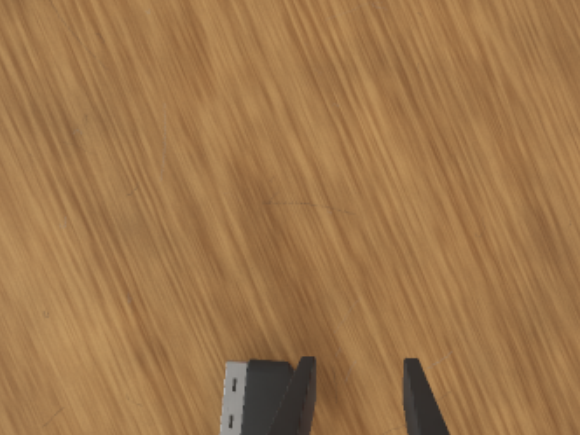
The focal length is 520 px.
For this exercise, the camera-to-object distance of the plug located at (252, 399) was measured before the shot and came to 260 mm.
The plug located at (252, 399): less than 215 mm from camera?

nope

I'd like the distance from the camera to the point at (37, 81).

about 293 mm

